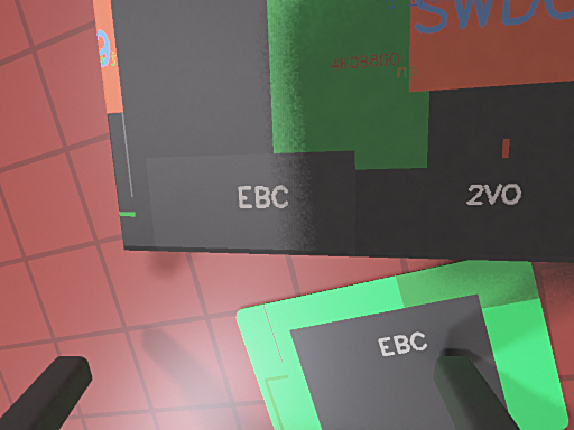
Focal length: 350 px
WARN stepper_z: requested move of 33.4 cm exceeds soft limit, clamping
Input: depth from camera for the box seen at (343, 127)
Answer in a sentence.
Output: I'd say 3.3 cm.
